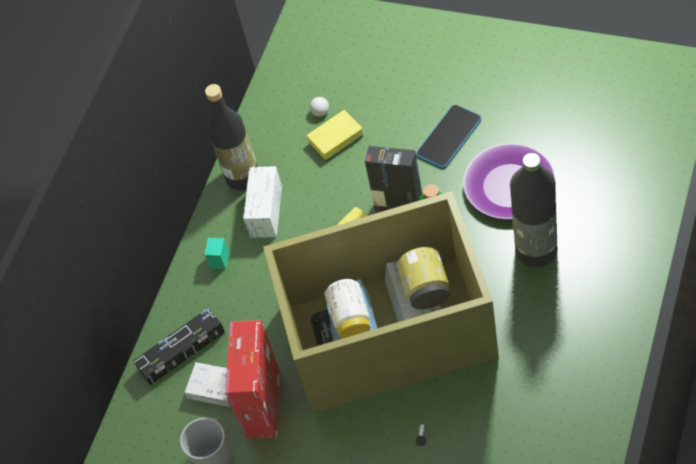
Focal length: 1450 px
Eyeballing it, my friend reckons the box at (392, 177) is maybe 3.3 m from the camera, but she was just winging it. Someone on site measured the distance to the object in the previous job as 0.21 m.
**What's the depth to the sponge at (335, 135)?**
The depth is 3.2 m.

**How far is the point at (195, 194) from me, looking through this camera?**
Maybe 3.6 m.

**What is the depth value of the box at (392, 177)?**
2.9 m, roughly.

